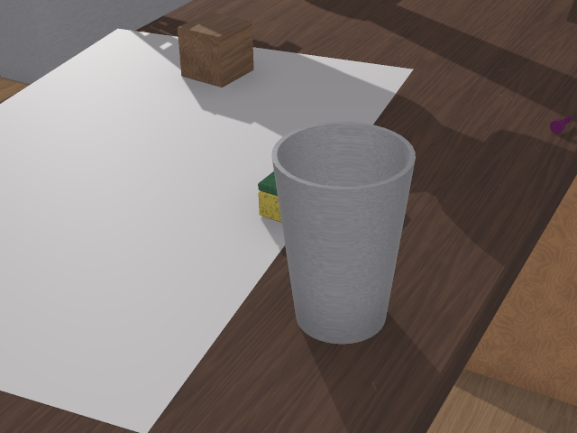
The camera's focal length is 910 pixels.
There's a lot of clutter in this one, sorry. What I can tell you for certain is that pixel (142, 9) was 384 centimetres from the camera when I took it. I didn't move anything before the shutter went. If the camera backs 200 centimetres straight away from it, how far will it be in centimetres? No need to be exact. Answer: 584 centimetres
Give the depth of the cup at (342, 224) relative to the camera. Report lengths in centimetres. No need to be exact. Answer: 59 centimetres
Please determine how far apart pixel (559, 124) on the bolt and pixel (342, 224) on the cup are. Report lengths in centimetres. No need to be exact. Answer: 42 centimetres
